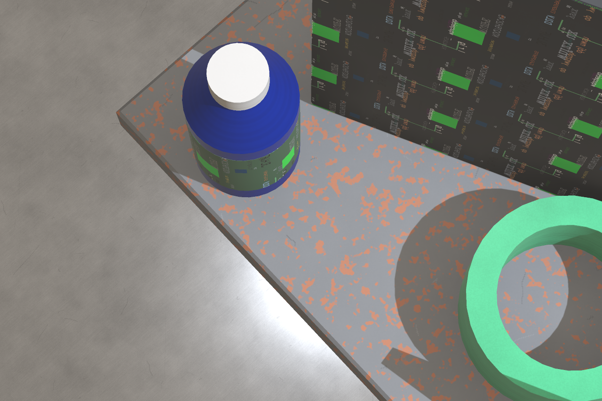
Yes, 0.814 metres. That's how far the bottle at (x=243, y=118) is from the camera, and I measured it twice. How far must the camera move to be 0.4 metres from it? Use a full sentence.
It works out to 0.414 metres.
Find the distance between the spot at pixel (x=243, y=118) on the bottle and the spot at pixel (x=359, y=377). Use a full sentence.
The straight-line distance between the spot at pixel (x=243, y=118) on the bottle and the spot at pixel (x=359, y=377) is 0.182 metres.
